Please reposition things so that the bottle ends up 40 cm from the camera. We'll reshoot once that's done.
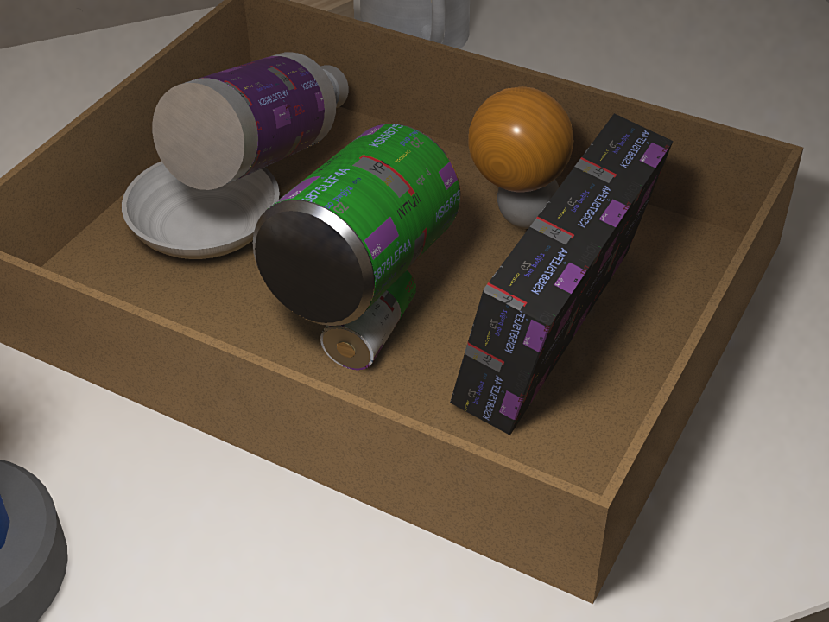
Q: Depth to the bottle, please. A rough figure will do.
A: 72 cm
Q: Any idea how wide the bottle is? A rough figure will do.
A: 6 cm
